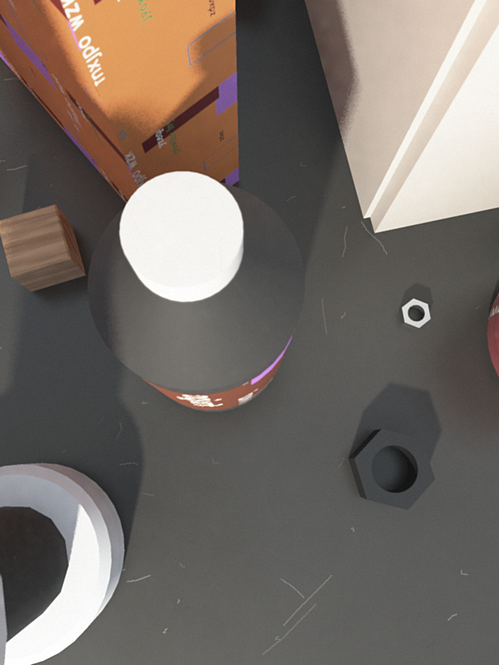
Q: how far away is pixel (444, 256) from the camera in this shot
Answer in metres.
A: 0.306 m
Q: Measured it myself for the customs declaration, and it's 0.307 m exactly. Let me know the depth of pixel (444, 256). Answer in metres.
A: 0.307 m
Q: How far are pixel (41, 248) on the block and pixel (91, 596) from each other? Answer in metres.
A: 0.153 m
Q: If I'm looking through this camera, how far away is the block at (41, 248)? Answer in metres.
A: 0.277 m
